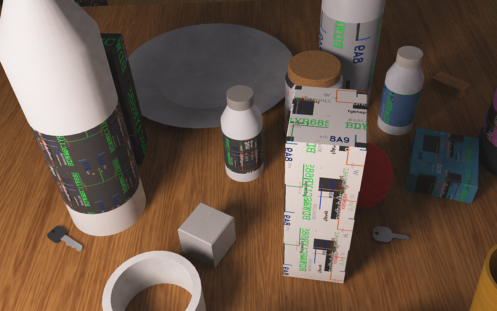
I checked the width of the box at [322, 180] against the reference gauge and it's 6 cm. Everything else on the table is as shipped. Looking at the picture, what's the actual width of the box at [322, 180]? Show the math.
True size = 6.0 cm (your figure)
No estimate is needed, so the answer is 6.0 cm.
